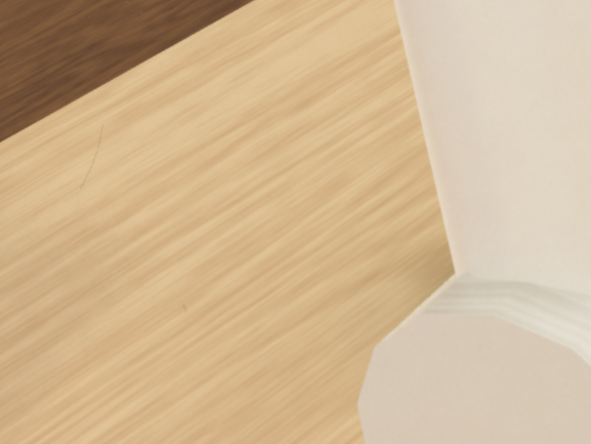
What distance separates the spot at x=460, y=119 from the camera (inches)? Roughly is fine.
14 in
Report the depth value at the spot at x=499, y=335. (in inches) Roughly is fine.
14 in
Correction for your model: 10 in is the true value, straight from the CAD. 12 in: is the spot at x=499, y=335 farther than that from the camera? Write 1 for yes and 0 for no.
0
